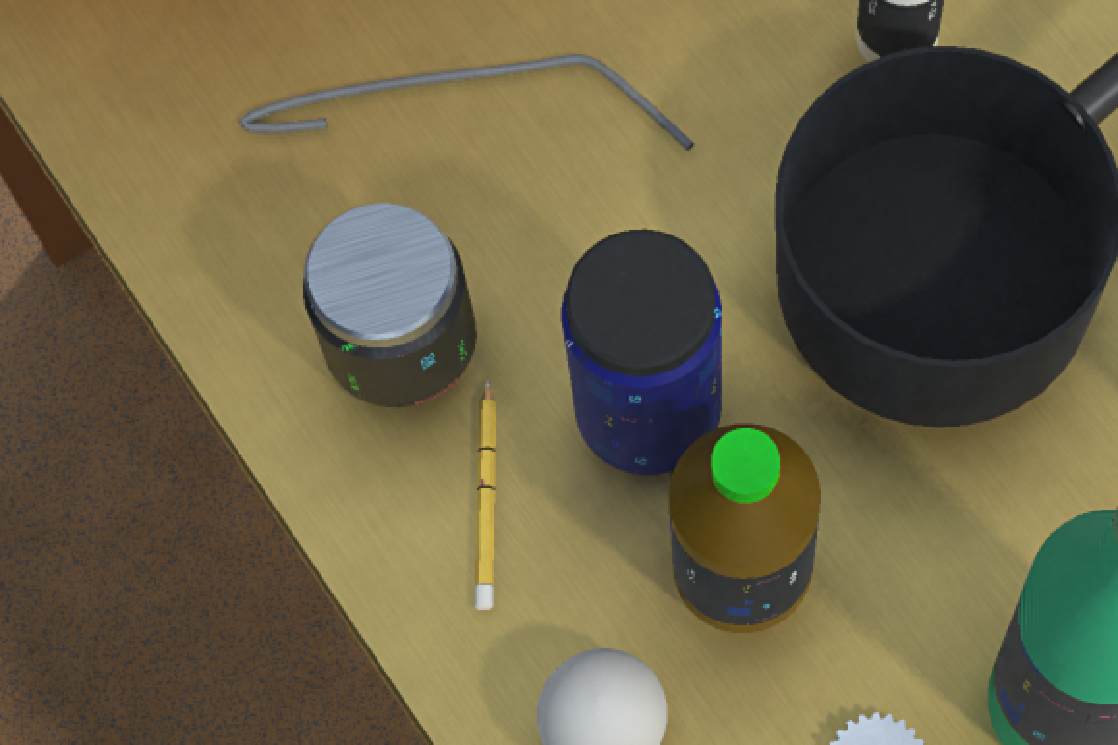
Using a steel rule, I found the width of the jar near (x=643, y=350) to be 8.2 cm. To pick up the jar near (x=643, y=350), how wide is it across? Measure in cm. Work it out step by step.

True size: about 8.2 cm (from the question)
No estimate is needed, so the answer is 8.2 cm.
